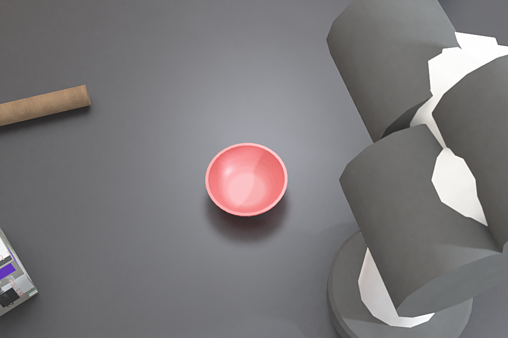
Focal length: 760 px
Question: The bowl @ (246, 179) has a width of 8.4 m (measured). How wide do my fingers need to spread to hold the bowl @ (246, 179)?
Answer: I think there's been a mix-up: it looks like 8.4 cm, not 8.4 m.

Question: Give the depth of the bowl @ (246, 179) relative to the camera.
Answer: ~85.1 cm.

